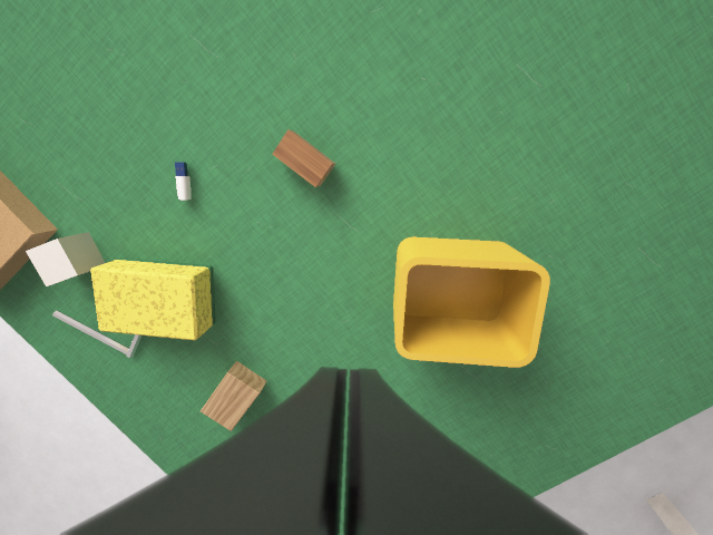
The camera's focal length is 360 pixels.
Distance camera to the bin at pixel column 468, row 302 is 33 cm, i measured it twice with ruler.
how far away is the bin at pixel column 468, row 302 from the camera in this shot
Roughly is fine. 33 cm.
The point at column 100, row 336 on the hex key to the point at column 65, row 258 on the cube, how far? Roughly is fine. About 9 cm.
